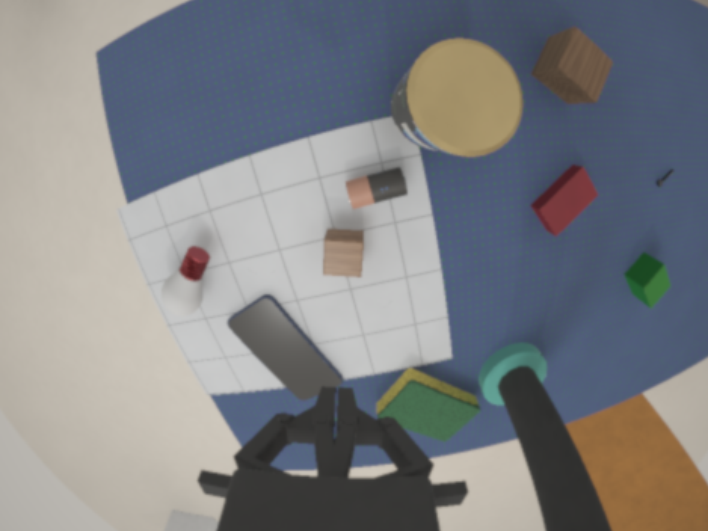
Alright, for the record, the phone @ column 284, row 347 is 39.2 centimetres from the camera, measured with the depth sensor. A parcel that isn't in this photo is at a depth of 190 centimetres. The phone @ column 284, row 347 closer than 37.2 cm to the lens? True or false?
False.
